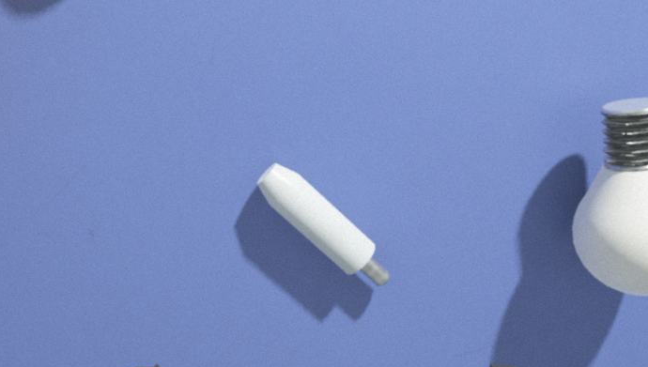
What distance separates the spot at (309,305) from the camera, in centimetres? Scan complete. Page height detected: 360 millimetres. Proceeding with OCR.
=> 19.1 centimetres.
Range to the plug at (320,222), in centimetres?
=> 17.1 centimetres.
